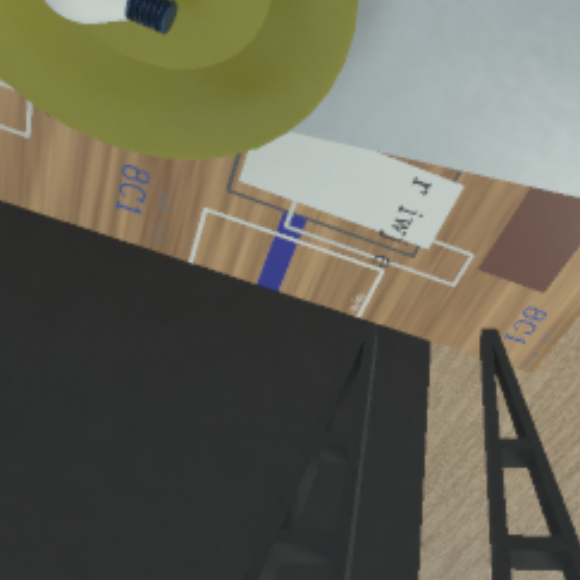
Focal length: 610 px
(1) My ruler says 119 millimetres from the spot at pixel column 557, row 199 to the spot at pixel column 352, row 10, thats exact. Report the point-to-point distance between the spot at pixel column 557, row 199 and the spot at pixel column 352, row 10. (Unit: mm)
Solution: 119
